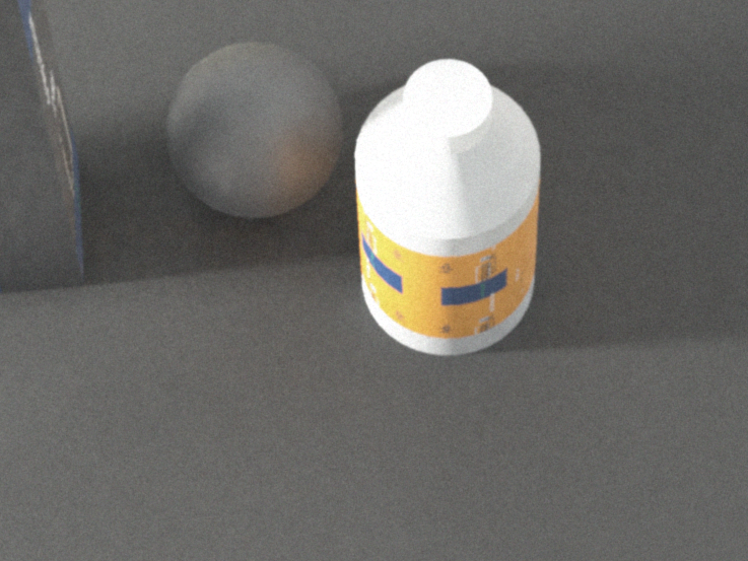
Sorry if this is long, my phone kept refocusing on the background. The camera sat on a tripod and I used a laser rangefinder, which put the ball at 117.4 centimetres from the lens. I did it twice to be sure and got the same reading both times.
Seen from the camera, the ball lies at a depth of 117.4 centimetres.
